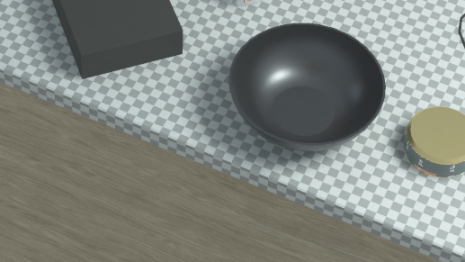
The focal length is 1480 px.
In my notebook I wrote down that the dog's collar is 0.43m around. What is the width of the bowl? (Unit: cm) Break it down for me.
Distance from the camera ≈ 175.9 cm
Edges: (229, 86), (385, 86)
Size in pixels = 385 - 229 = 156 px
Real size = distance from the camera × size in pixels / focal length = 175.9 × 156 / 1480 = 18.5 cm
